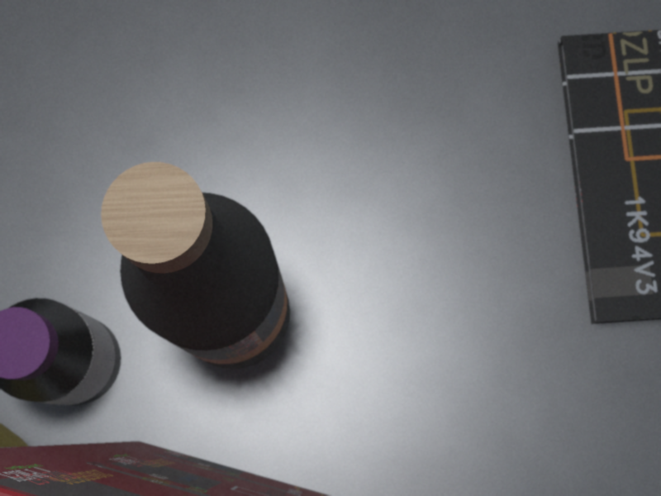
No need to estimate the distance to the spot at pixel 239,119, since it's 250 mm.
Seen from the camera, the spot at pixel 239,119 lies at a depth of 250 mm.
